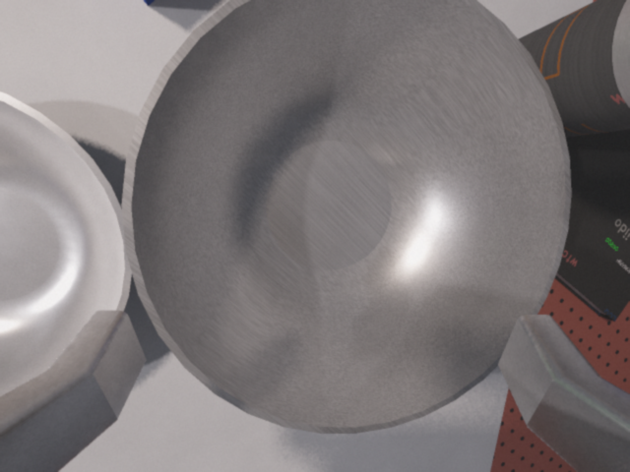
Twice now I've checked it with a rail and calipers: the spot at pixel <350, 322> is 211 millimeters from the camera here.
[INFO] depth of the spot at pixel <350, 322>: 211 millimeters.
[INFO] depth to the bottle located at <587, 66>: 140 millimeters.
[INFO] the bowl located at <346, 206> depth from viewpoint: 216 millimeters.
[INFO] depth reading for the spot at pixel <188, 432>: 220 millimeters.
